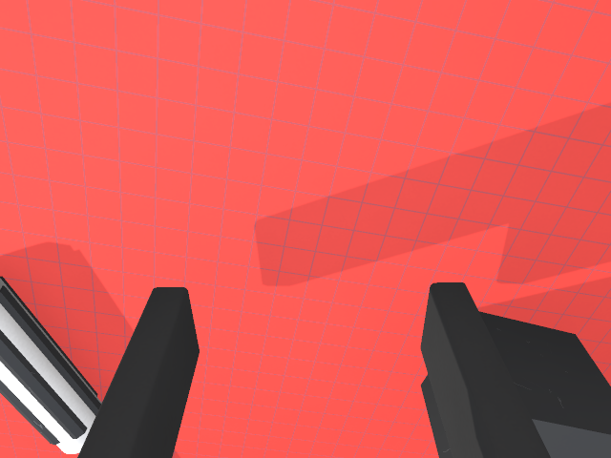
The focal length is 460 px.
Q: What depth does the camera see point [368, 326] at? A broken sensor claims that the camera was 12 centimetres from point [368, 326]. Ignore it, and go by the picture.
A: Around 14.6 centimetres.
